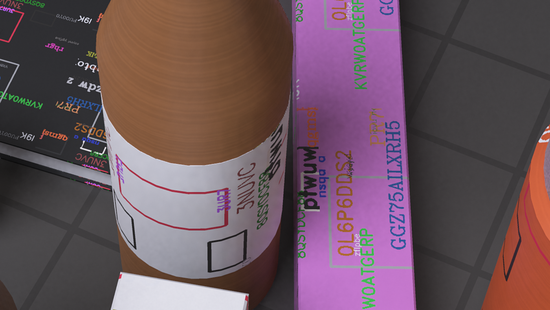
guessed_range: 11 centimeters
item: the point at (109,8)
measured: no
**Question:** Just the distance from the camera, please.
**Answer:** approximately 43.7 centimeters

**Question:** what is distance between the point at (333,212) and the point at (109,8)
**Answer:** approximately 13.9 centimeters

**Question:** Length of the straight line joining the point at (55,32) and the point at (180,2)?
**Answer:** approximately 20.6 centimeters

